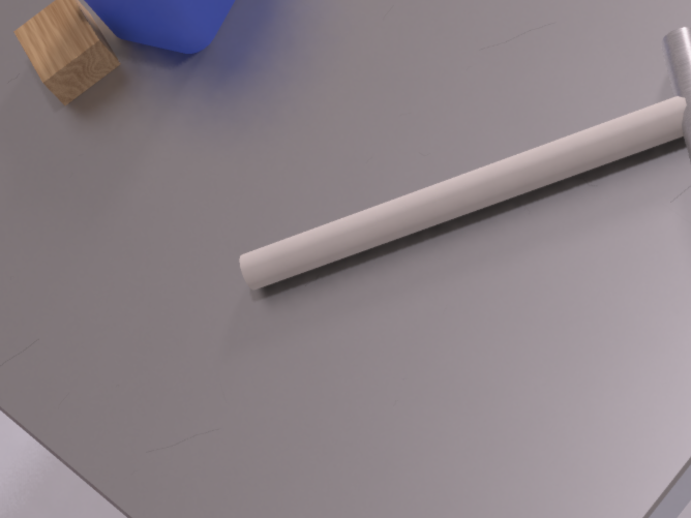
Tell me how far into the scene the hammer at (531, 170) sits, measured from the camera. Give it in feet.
~4.7 ft

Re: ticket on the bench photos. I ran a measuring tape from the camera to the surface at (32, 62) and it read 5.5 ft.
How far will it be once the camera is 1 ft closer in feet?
4.5 ft

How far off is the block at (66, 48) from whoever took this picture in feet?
~5.5 ft

